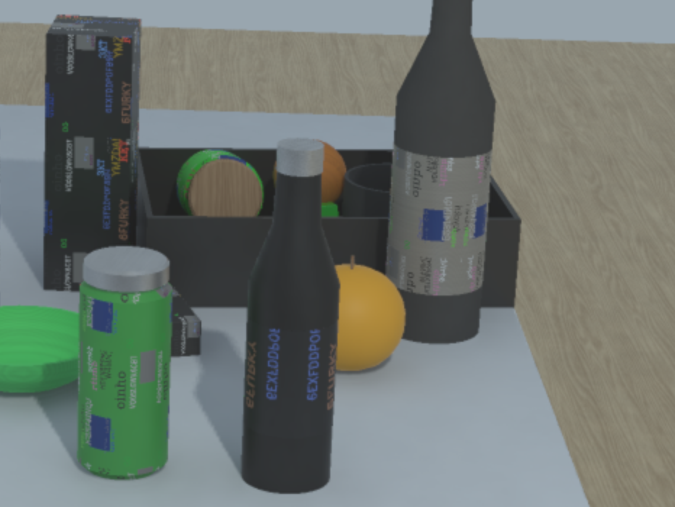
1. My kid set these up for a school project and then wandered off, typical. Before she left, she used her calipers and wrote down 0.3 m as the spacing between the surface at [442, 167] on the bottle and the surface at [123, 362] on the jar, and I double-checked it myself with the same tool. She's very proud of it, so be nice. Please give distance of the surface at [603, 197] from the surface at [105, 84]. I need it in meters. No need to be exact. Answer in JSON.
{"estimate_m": 2.6}
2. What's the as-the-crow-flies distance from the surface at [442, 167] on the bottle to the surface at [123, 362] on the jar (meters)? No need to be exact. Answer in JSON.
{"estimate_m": 0.3}
